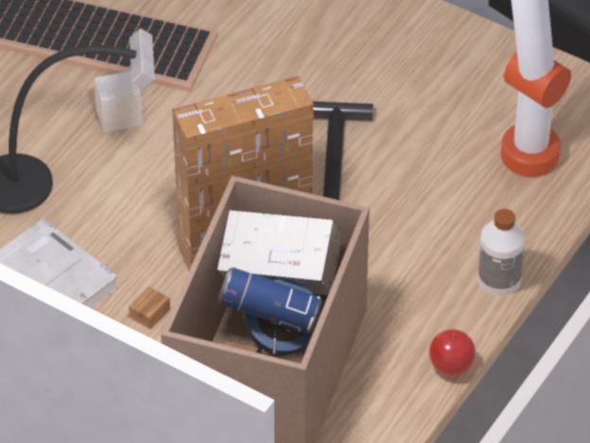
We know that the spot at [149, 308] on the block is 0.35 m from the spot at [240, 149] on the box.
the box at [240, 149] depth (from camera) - 4.91 m
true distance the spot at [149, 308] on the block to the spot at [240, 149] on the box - 0.35 m
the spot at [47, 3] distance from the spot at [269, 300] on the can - 1.11 m
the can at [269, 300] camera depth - 4.74 m
